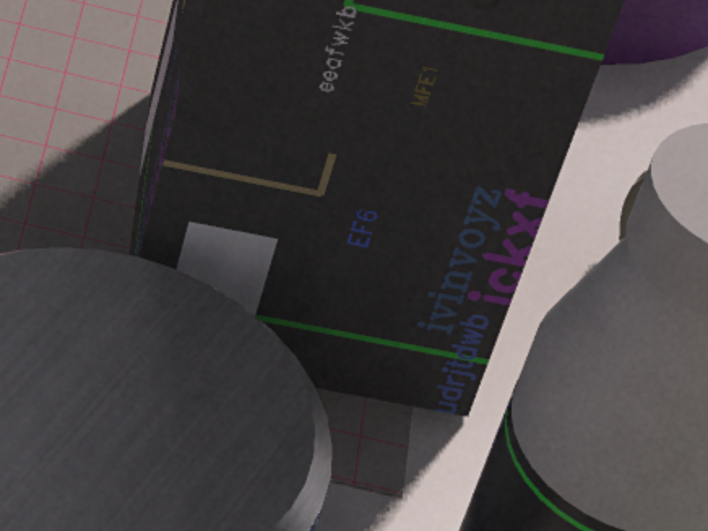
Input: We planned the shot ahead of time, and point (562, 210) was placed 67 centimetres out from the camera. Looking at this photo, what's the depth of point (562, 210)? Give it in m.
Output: 0.67 m
